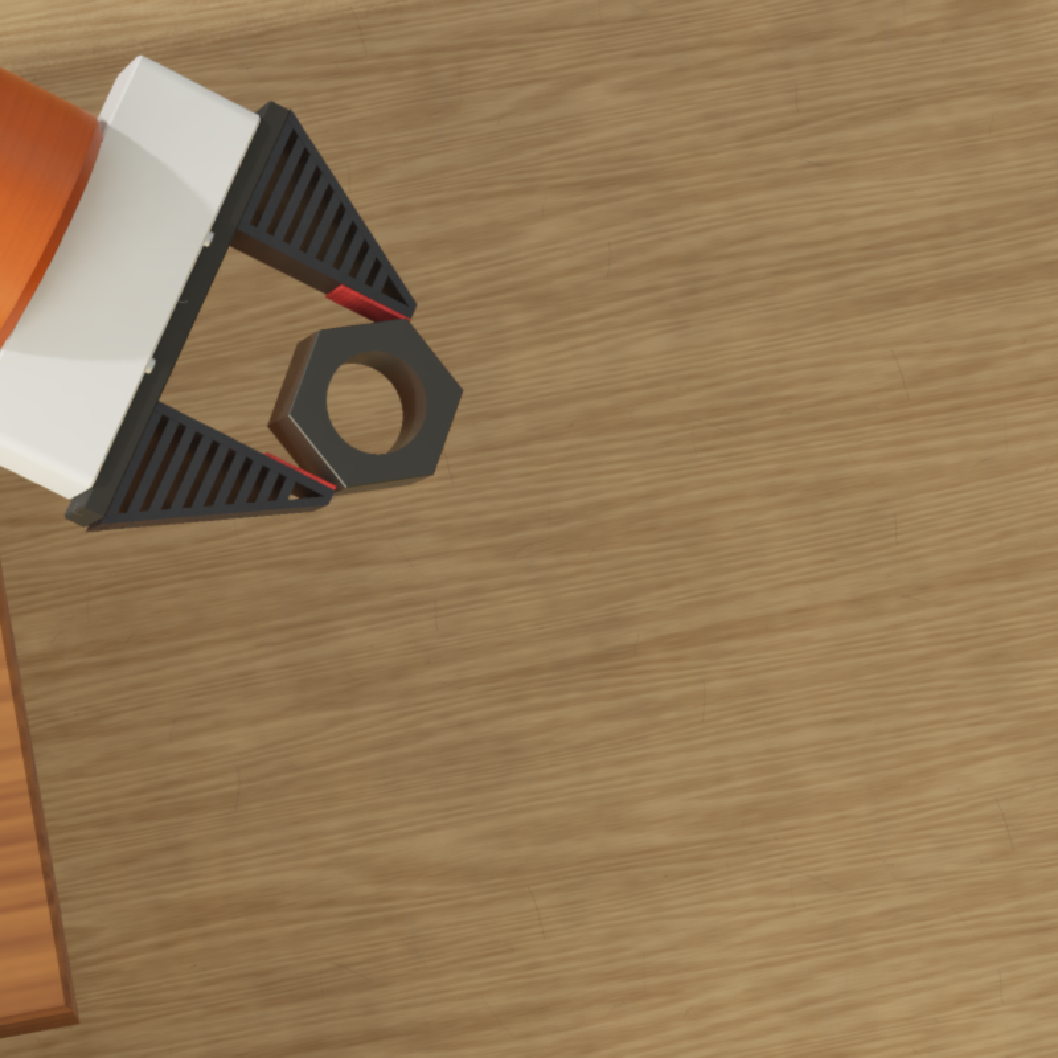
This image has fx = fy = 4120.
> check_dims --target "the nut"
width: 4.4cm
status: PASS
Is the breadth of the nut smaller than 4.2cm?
no
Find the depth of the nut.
about 105.4cm
